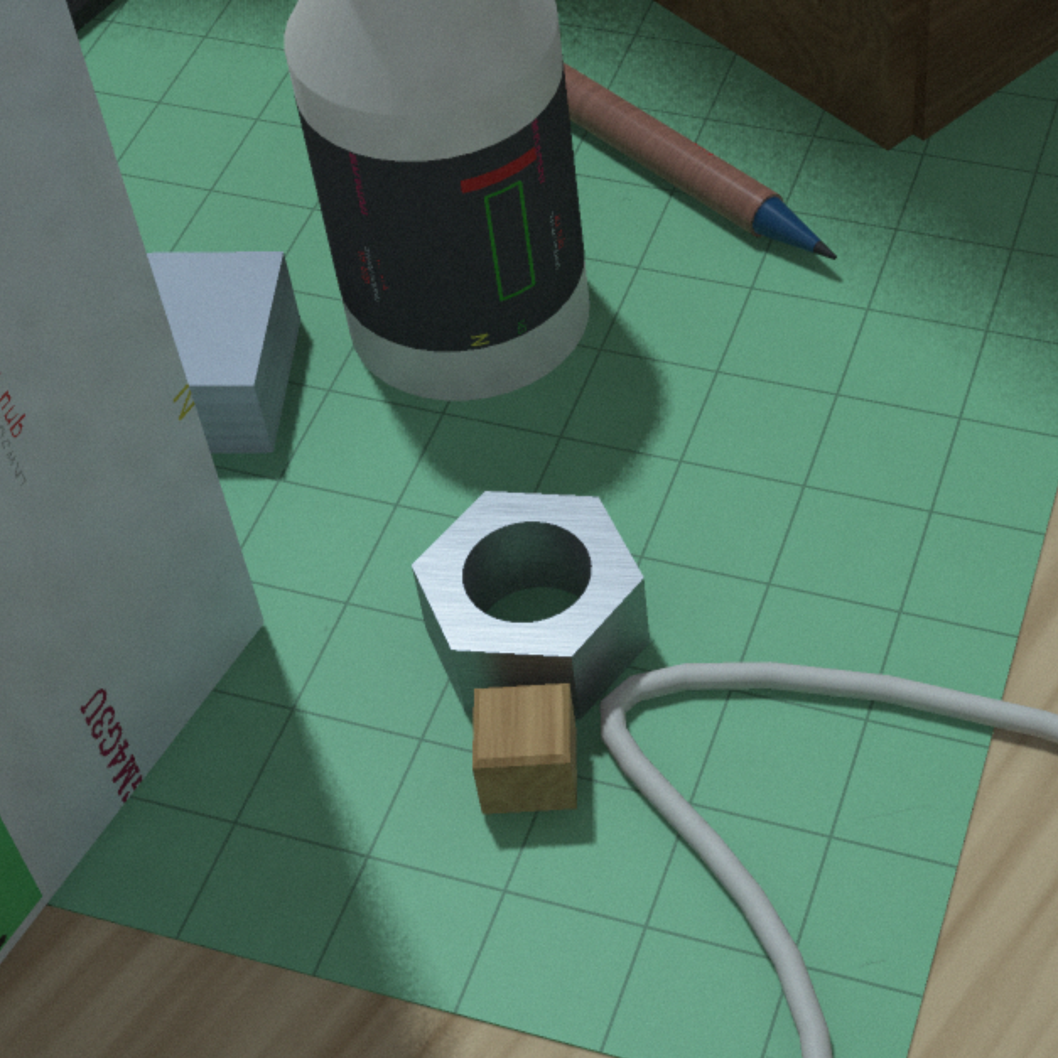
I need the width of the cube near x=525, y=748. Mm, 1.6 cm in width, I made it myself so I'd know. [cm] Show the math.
Real size ~ 1.6 cm (as stated)
There's nothing to calculate: the width is 1.6 cm.
